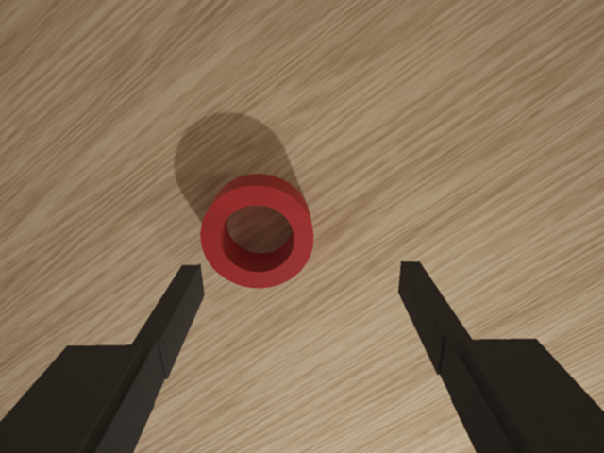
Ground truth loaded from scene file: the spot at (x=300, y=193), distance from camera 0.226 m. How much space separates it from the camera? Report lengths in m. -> 0.226 metres
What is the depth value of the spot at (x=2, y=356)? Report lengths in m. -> 0.265 metres
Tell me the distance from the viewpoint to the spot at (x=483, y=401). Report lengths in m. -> 0.083 metres
